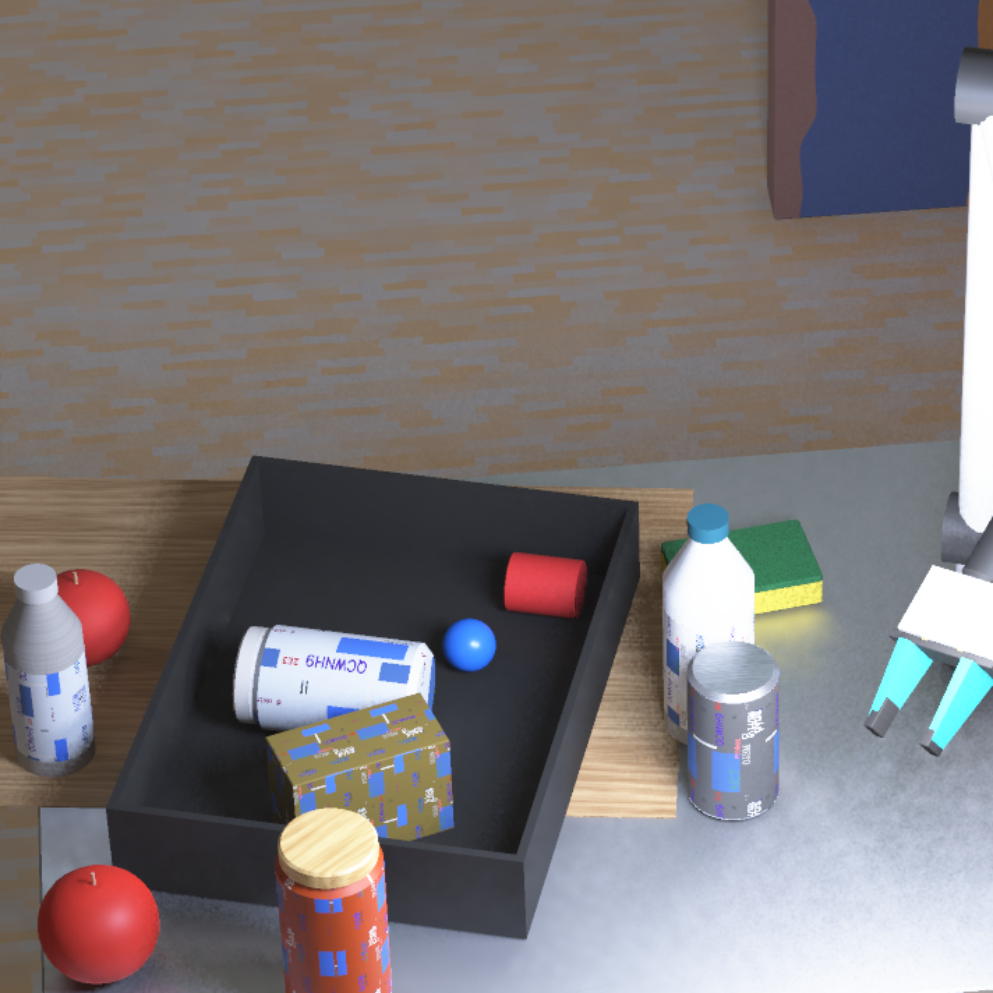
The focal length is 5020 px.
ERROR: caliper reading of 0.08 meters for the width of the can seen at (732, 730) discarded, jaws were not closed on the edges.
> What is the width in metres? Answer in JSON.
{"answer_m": 0.06}
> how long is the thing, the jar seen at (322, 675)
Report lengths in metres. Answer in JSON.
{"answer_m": 0.14}
